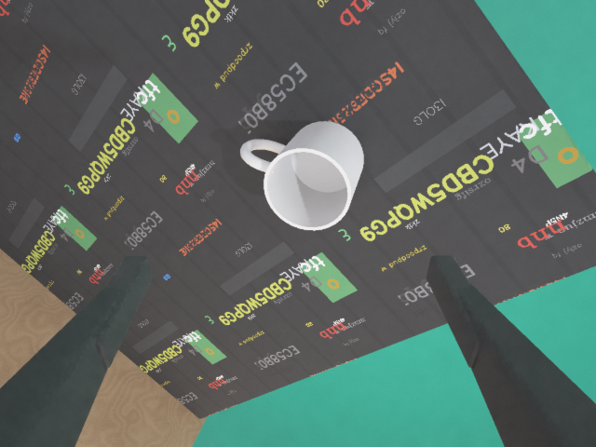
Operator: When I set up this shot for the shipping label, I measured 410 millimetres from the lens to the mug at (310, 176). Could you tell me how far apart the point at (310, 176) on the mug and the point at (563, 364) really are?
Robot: It comes to 1497 millimetres.
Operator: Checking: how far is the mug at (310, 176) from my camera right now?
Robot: Based on your figure, 410 millimetres.
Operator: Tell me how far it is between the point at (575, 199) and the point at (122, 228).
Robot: Straight line: 530 millimetres.
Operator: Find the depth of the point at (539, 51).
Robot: Depth: 973 millimetres.
